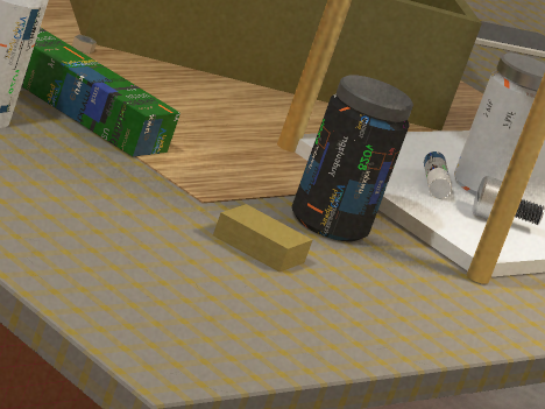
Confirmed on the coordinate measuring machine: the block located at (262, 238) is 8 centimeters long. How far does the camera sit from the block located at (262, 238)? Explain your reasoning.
Physical span: about 8.0 cm, as given
Opposite edges: (220, 215), (304, 260)
Span in pixels = sqrt((304 - 220)^2 + (260 - 215)^2) = 95 px
Focal length: about 2500 px
Depth = focal length * physical span / span in pixels = 2500 * 8.0 / 95 = 210.5 cm
